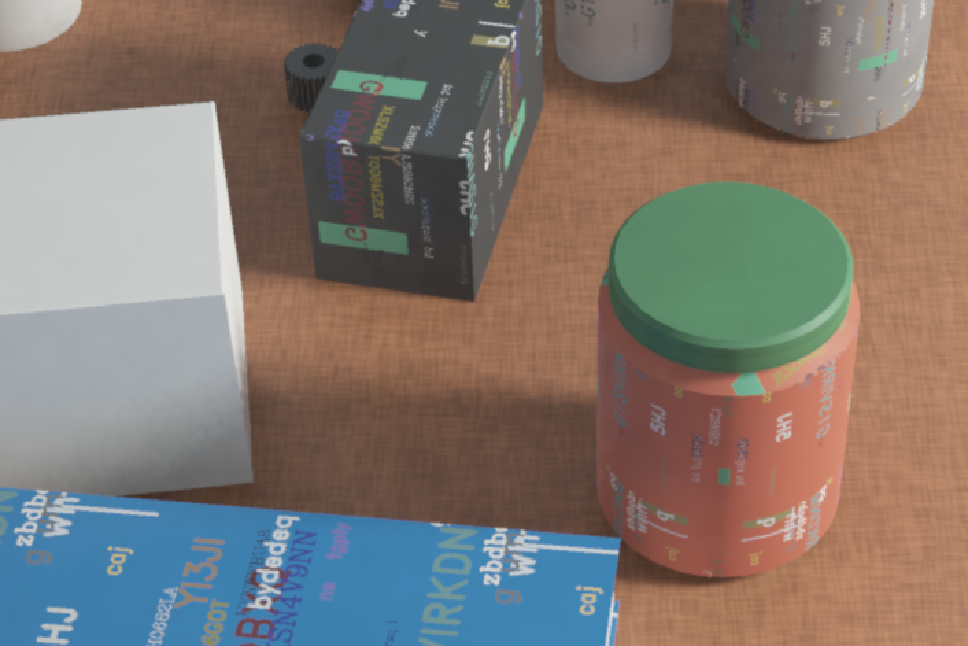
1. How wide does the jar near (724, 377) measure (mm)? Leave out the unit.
86
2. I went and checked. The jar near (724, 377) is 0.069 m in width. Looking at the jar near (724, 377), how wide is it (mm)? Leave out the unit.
69
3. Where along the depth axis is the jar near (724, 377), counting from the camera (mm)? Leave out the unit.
639
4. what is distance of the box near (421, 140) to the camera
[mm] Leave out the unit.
736
